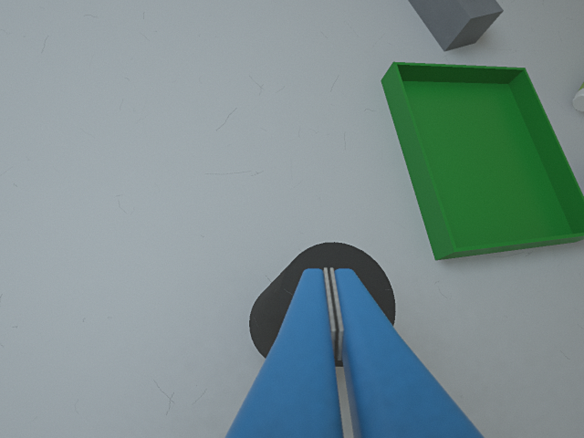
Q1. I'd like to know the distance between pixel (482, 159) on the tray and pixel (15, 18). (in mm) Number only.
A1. 333

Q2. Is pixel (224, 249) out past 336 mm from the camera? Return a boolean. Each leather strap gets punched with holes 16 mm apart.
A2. false

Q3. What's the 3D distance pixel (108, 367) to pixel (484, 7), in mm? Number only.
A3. 365

